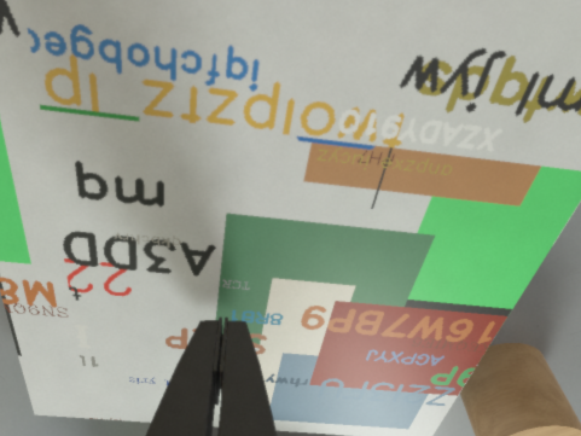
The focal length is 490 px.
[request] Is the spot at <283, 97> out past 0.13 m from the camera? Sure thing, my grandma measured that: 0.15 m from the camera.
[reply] Yes
